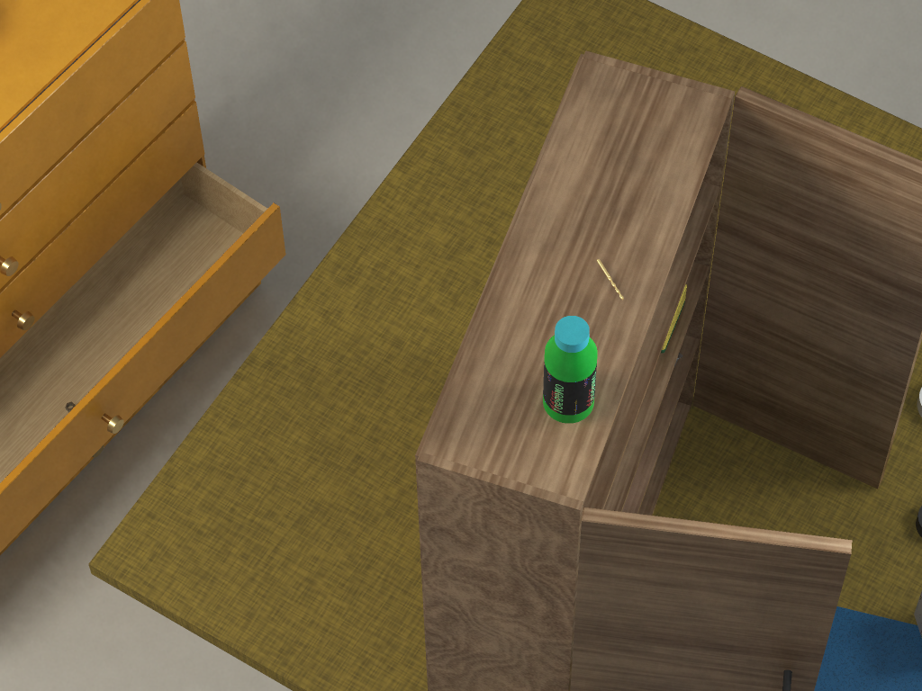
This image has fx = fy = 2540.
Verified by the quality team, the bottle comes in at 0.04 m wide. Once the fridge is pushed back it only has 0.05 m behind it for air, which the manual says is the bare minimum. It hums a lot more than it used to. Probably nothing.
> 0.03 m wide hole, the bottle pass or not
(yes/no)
No
